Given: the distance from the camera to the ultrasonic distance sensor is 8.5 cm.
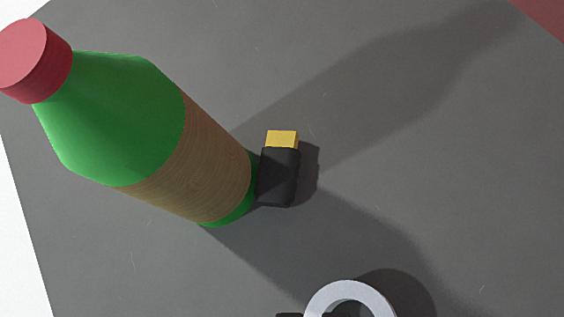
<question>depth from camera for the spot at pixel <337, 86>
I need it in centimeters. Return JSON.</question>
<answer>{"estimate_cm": 30.9}</answer>
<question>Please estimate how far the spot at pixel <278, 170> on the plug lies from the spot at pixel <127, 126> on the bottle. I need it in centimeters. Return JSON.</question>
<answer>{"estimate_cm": 11.8}</answer>
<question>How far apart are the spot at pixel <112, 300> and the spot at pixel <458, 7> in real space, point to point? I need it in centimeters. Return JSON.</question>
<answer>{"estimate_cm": 31.8}</answer>
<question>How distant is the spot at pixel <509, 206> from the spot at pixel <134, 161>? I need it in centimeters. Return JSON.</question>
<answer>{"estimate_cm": 20.5}</answer>
